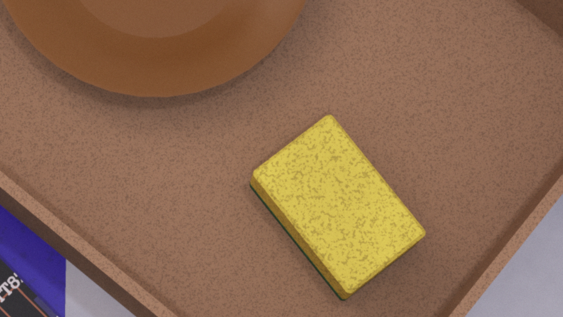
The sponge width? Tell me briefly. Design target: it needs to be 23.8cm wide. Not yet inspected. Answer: Edge to edge, the sponge spans 6.2cm.
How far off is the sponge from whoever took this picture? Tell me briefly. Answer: The scene depth at the sponge is 93.7cm.
